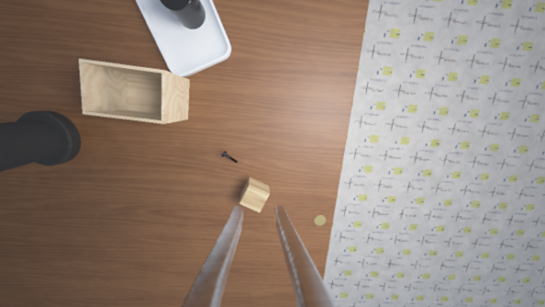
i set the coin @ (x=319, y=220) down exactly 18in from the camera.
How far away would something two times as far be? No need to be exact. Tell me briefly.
That would be 36in.
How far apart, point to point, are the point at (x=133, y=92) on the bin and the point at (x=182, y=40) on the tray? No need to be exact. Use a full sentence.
Measured in 3D, the distance from the point at (x=133, y=92) on the bin to the point at (x=182, y=40) on the tray is 5in.
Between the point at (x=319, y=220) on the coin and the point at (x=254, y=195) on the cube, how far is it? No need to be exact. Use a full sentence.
The vector from the point at (x=254, y=195) on the cube to the point at (x=319, y=220) on the coin has a length of 7in.
